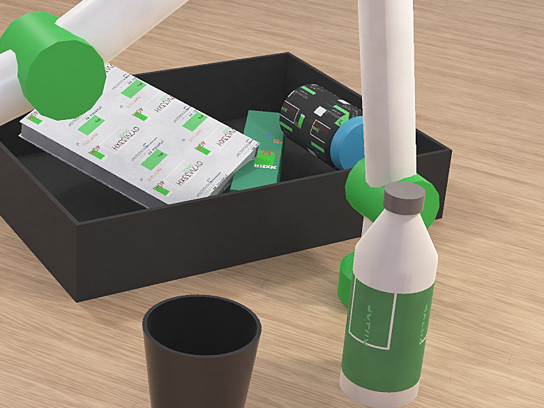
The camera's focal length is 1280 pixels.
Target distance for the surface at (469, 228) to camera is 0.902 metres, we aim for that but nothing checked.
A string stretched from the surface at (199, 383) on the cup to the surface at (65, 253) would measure 0.285 metres.
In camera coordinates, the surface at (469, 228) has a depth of 1.277 metres.
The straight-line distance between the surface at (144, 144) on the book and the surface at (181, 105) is 0.072 metres.
